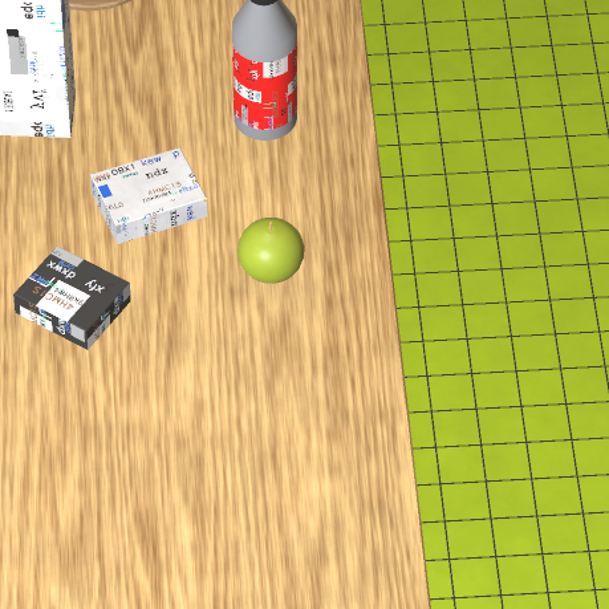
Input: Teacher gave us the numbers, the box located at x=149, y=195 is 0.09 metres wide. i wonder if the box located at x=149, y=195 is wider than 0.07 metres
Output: yes
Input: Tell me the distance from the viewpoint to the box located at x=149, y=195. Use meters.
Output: 3.09
